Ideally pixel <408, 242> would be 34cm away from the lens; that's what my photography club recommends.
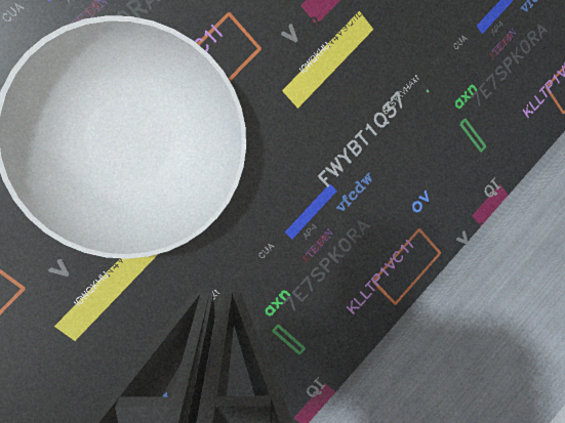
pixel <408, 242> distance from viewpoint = 42cm
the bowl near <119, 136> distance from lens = 32cm
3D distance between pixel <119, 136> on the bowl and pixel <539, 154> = 39cm
